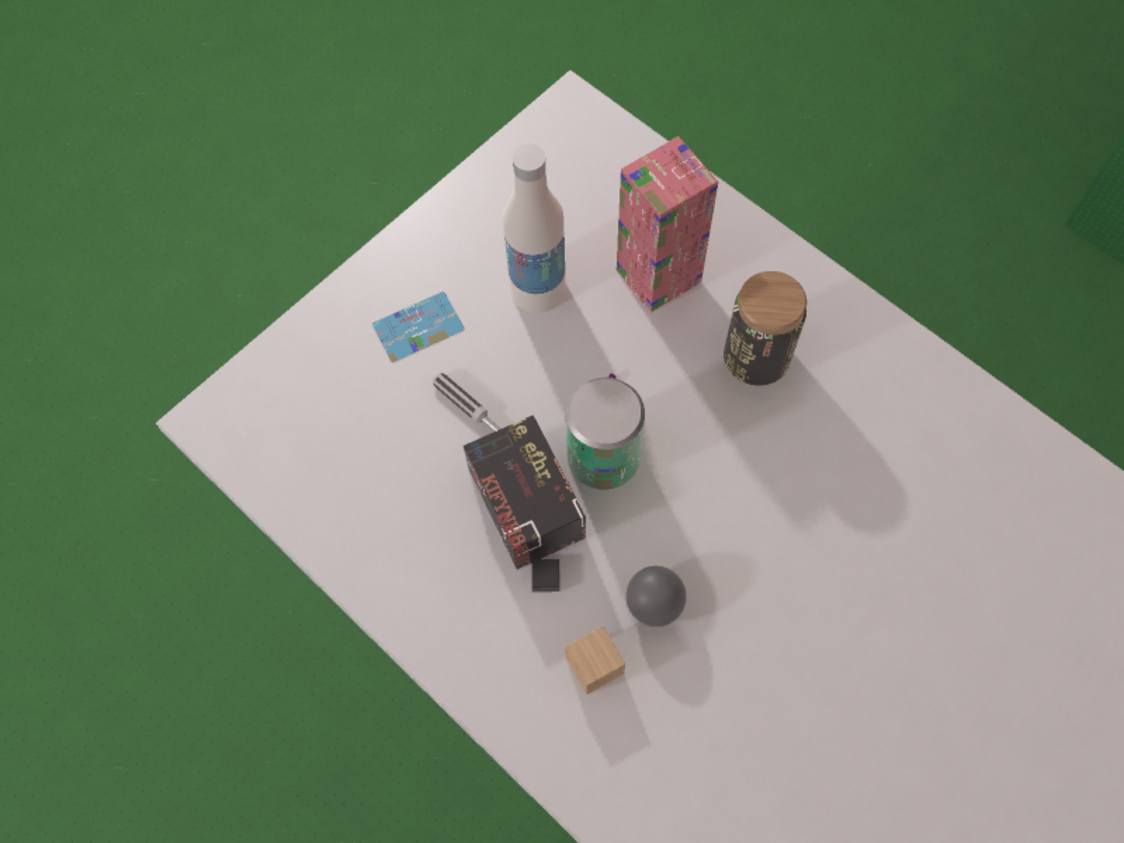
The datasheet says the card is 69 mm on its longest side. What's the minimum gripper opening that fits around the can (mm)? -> 59 mm
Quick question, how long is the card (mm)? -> 69 mm
